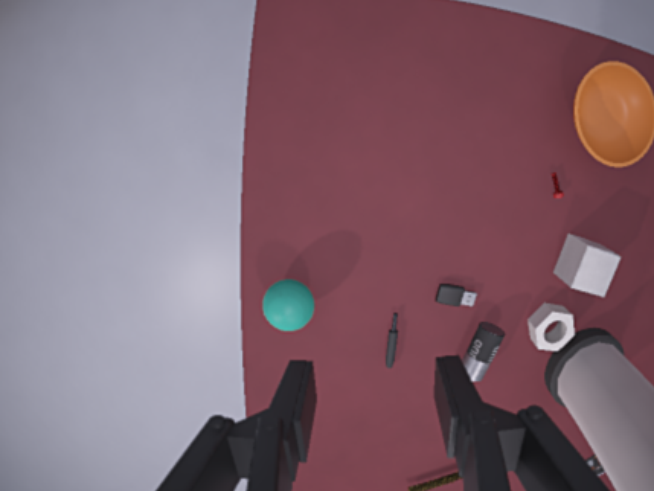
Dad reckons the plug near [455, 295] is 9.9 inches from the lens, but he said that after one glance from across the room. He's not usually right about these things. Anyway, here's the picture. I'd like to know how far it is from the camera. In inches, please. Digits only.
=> 13.5
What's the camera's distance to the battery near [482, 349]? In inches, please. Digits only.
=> 13.3
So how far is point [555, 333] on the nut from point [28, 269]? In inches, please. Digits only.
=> 67.7
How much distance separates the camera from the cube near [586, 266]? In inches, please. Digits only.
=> 11.6
